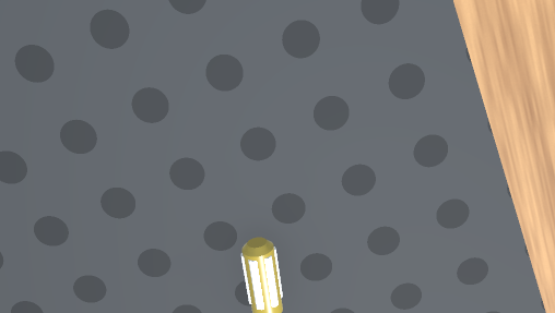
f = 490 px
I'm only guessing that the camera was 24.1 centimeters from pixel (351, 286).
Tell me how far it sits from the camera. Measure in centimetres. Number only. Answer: 25.9
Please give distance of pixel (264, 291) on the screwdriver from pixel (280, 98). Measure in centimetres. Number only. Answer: 9.3
